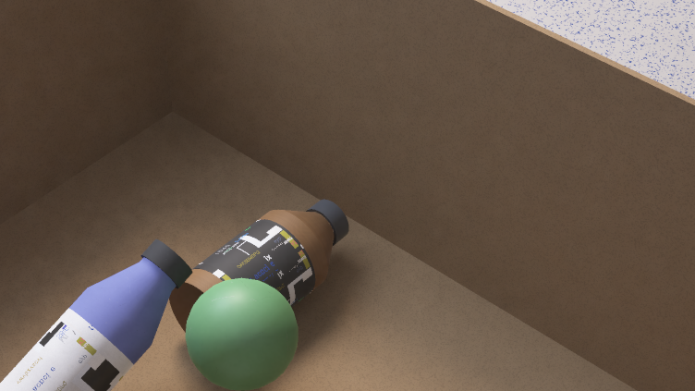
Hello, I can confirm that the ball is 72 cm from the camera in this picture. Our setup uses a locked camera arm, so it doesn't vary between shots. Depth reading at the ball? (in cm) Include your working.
Distance from the camera ≈ 72.0 cm, as given
There's nothing to calculate: the depth is 72.0 cm.
